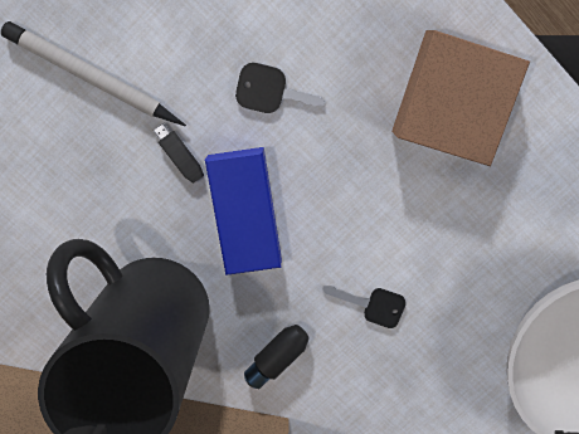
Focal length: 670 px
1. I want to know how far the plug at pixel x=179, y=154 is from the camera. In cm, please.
40cm, roughly.
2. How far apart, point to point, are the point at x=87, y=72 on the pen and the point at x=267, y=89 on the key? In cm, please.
I get 10.3cm.
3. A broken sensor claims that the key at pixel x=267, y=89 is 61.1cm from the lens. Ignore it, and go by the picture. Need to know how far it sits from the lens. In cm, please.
The camera is 39.2cm from the key at pixel x=267, y=89.
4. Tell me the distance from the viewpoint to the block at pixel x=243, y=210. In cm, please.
I'd estimate 39.7cm.
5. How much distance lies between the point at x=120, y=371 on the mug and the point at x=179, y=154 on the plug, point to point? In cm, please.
Estimated: 13.4cm.
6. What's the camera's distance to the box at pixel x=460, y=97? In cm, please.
Its depth is about 36.7cm.
